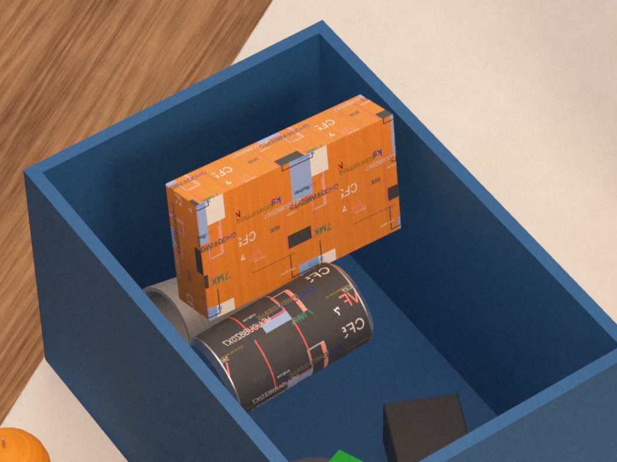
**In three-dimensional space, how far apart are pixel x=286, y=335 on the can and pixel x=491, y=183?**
0.37 metres

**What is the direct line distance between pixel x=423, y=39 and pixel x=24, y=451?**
0.56 metres

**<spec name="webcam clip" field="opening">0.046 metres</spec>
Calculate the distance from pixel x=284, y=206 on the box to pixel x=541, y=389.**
0.24 metres

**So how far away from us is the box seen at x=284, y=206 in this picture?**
2.25 metres

